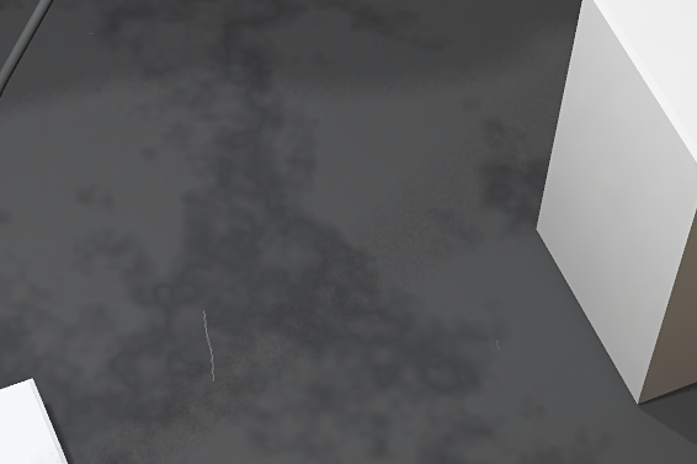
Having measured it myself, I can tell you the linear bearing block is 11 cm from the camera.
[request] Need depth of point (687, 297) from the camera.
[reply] 77.6 cm
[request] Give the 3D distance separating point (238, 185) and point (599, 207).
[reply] 15.4 cm
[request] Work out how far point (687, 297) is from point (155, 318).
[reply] 20.3 cm
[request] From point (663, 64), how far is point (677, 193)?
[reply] 4.3 cm
